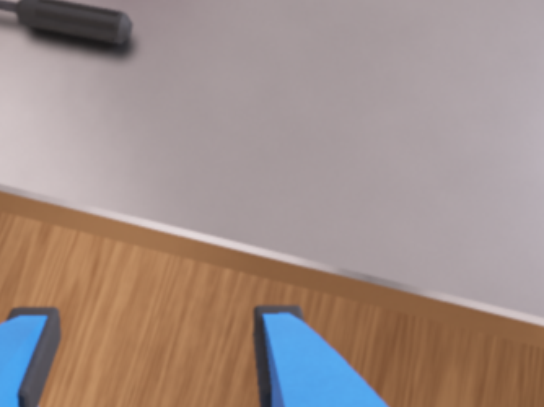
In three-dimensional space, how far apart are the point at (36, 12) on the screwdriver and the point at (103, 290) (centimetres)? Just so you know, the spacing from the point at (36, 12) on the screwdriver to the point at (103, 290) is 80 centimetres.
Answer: 80 centimetres
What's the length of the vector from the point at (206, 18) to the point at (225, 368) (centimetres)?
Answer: about 77.3 centimetres
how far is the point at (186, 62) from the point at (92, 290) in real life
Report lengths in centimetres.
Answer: about 80.4 centimetres
